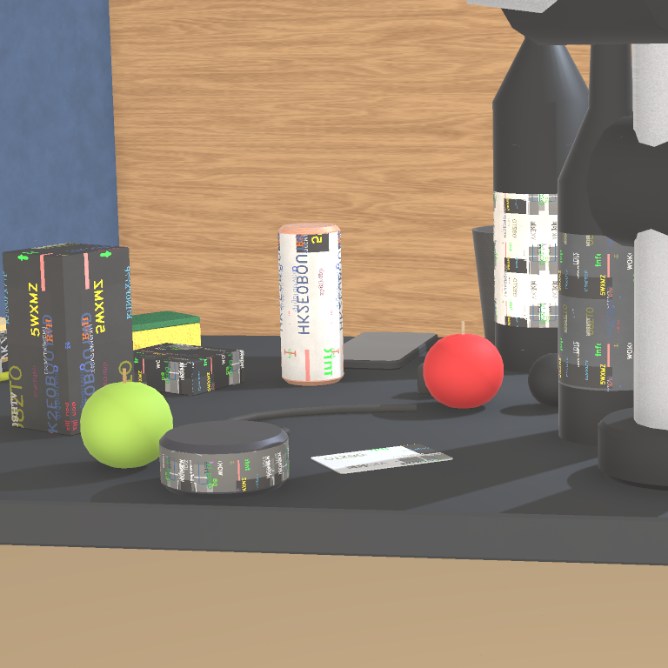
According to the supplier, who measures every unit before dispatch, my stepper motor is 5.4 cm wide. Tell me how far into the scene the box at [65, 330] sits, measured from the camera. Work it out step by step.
True size ≈ 9.5 cm
Opposite edges: (7, 341), (132, 336)
Apparent size = √((132 - 7)² + (341 - 336)²) = 125 px
Focal length ≈ 1840 px
Depth = focal length · true size / apparent size = 1840 · 9.5 / 125 = 139.8 cm
